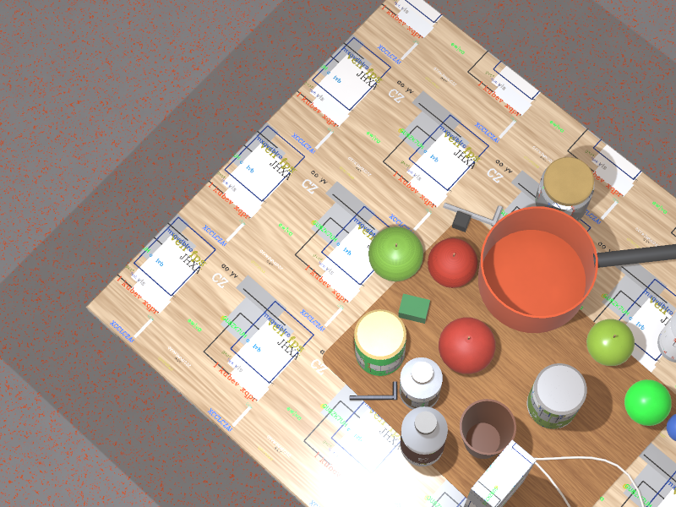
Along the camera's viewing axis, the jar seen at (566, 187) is 217 cm out.
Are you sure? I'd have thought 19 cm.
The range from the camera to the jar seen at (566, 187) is 217 cm.
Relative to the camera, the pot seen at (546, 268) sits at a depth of 223 cm.
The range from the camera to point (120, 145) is 300 cm.
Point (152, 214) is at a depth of 295 cm.
